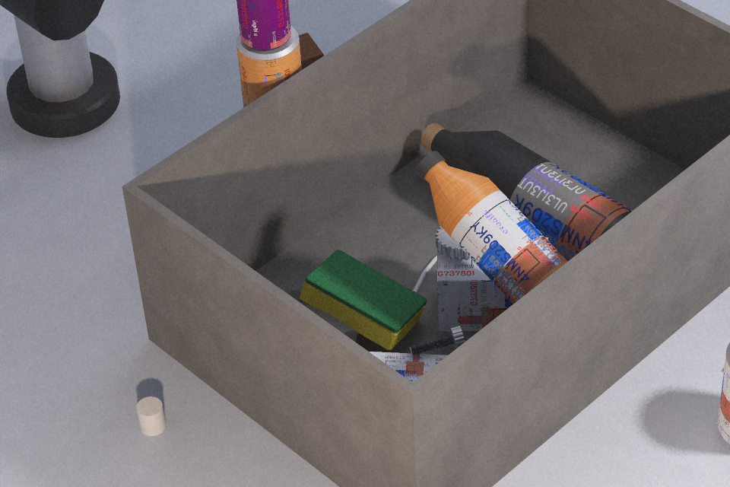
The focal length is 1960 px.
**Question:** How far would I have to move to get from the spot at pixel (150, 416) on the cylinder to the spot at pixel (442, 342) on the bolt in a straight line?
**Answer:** Around 30 cm.

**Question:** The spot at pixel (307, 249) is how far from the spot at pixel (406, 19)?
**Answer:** Around 27 cm.

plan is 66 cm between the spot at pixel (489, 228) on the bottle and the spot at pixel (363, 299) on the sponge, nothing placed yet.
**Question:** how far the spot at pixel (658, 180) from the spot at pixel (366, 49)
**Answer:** Around 38 cm.

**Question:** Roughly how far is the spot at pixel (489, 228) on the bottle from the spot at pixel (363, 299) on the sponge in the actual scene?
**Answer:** Around 18 cm.

